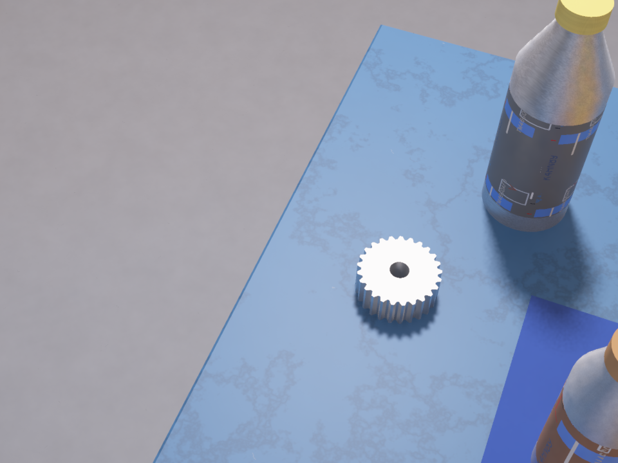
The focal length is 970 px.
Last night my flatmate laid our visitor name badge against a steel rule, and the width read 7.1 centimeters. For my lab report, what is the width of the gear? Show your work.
Depth: about 60.8 cm
Edges: (356, 275), (440, 284)
Size in pixels = sqrt((440 - 356)^2 + (284 - 275)^2) = 84 px
True size = depth * size in pixels / focal length = 60.8 * 84 / 970 = 5.3 cm
